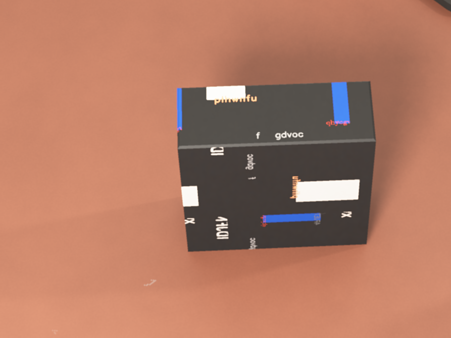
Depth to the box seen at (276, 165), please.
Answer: 59 cm
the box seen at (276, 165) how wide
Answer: 7 cm
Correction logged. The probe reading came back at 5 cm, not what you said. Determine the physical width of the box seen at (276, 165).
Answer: 5 cm
